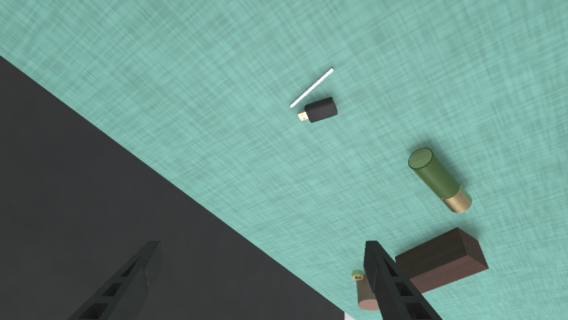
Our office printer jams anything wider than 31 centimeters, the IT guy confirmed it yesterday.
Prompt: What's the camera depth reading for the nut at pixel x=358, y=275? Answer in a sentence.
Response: I'd estimate 41 centimeters.

